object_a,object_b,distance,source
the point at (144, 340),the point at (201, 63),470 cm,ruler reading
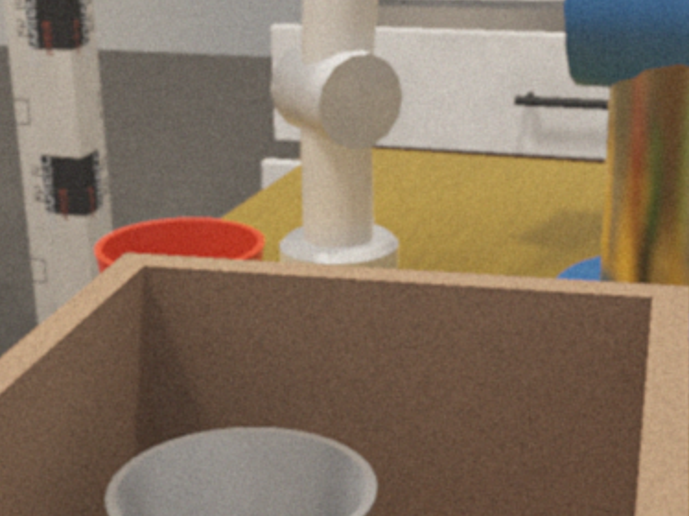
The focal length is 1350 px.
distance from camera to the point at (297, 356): 48.3 cm
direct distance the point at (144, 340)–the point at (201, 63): 470 cm
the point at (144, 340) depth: 49.1 cm
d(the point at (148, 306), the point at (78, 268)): 159.6 cm
